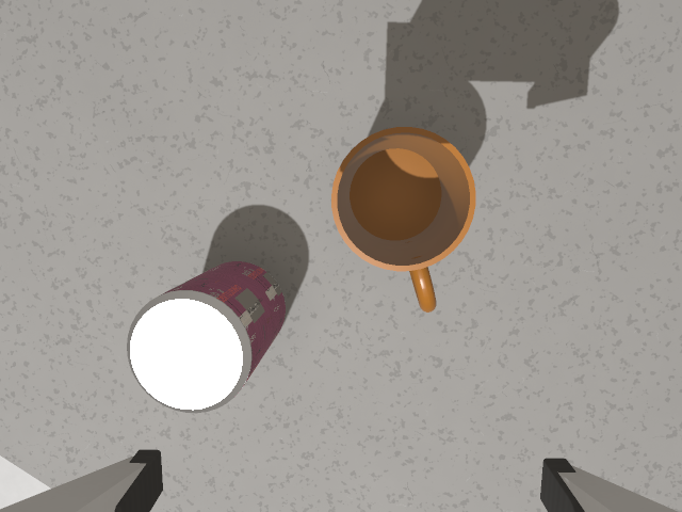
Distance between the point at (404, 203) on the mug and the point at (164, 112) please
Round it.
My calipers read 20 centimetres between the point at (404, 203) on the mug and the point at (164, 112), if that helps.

20 centimetres

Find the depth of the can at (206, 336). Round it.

about 28 centimetres

